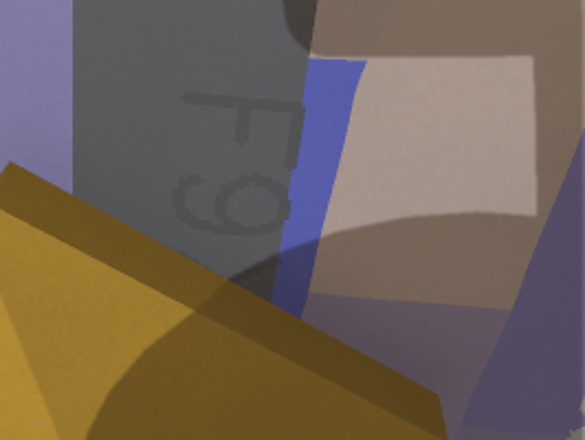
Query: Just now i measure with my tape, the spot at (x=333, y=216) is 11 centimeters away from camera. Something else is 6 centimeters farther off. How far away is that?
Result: 17 centimeters
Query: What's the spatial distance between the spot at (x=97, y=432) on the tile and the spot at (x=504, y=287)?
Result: 5.5 centimeters
